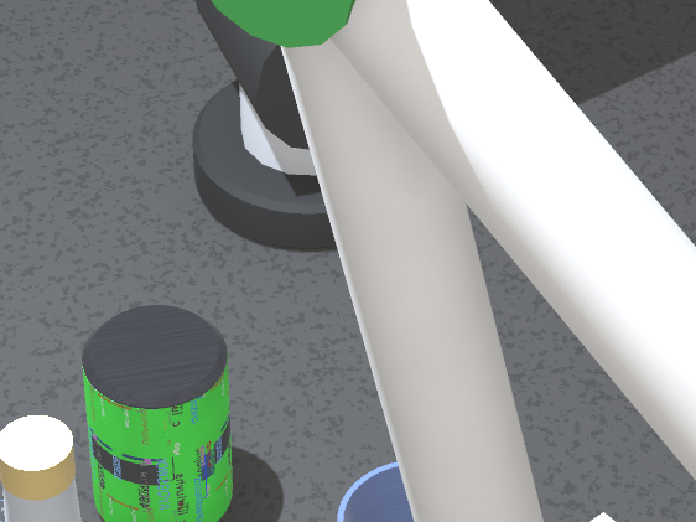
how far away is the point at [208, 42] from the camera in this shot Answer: 173.4 centimetres
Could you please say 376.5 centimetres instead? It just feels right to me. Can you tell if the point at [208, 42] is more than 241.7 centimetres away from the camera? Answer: no
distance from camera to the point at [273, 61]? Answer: 149.1 centimetres
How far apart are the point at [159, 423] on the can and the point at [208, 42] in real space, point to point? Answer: 43.9 centimetres
